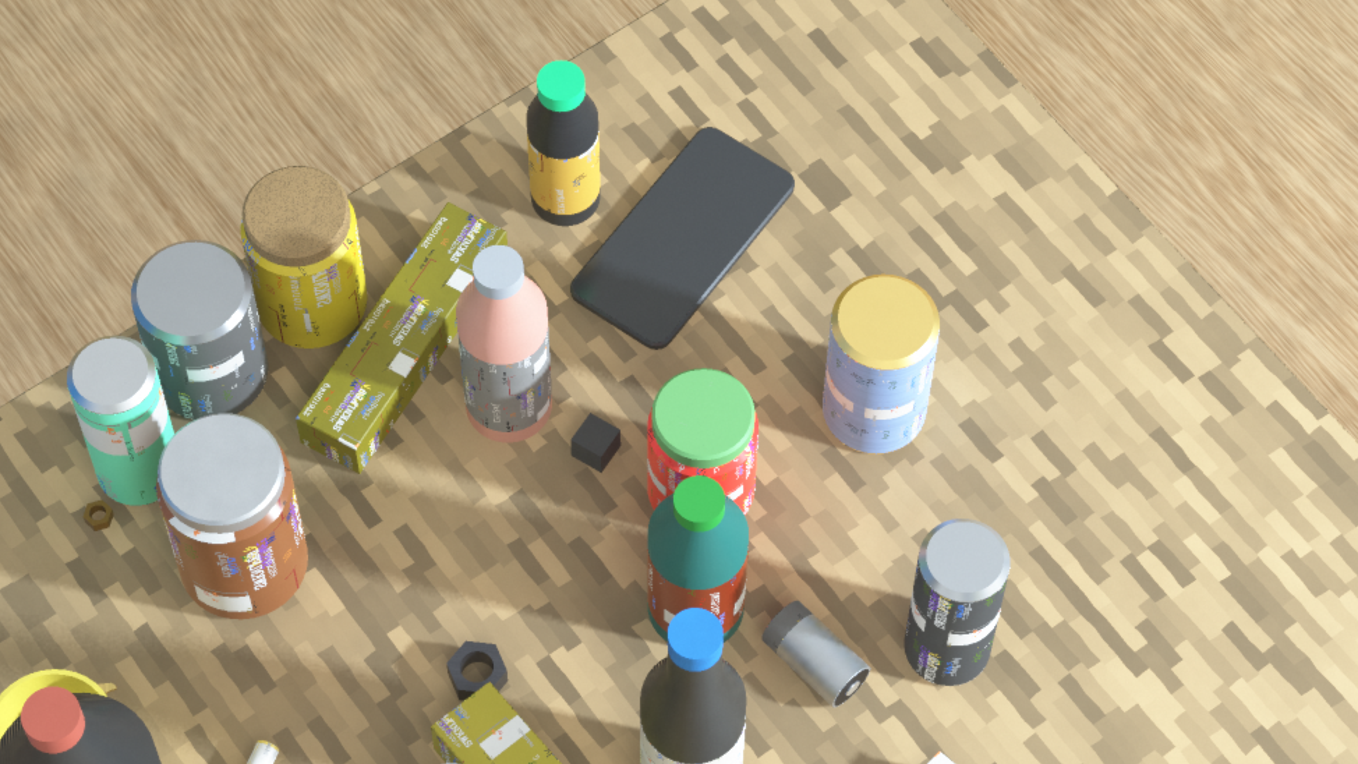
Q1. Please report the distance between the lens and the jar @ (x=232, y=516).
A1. 1.93 m

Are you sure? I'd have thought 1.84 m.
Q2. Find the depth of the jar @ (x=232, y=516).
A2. 1.93 m

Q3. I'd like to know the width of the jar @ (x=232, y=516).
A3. 0.08 m

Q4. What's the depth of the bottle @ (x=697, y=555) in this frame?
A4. 1.93 m

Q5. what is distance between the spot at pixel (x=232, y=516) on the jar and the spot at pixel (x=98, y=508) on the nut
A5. 0.18 m

